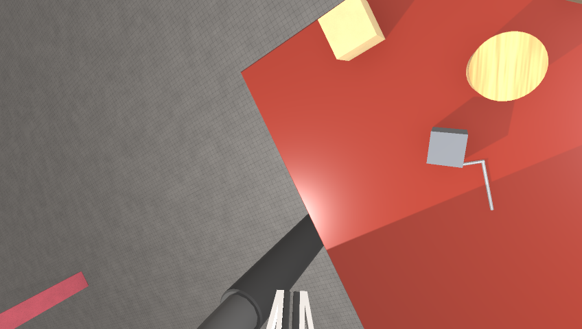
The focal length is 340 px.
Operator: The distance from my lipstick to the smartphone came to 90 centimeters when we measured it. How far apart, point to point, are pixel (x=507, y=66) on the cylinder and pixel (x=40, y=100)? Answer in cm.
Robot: 212 centimeters.
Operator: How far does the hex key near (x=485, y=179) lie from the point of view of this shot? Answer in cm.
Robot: 39.7 centimeters.
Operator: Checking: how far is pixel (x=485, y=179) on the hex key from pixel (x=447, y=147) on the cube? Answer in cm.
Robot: 7.1 centimeters.
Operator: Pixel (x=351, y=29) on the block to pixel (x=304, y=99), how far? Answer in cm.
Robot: 12.4 centimeters.
